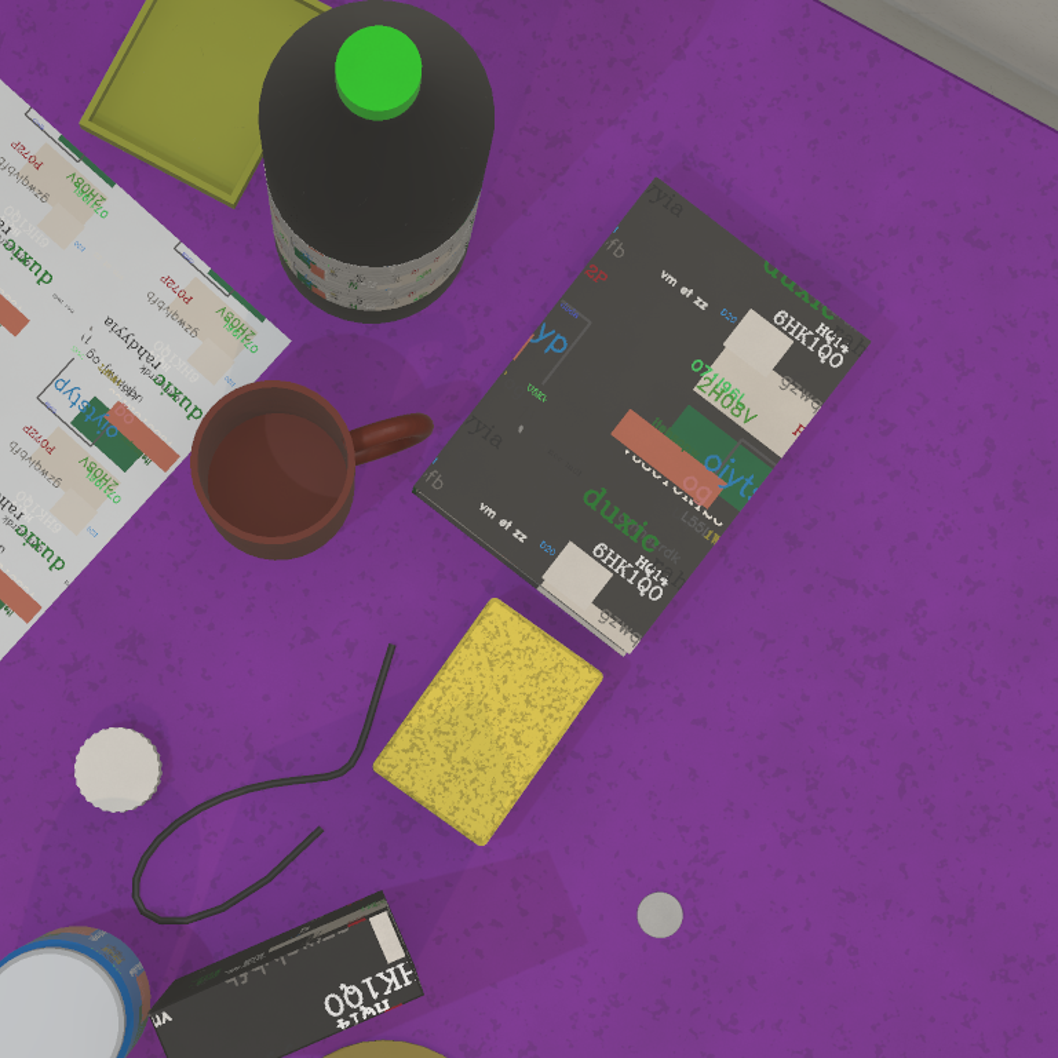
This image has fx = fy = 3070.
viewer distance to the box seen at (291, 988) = 45.9 inches
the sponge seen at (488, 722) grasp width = 2.3 inches
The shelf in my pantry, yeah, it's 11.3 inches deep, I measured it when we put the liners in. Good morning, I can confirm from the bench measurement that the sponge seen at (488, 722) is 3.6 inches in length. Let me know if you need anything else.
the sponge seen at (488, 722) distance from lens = 52.1 inches
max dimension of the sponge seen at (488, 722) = 3.6 inches
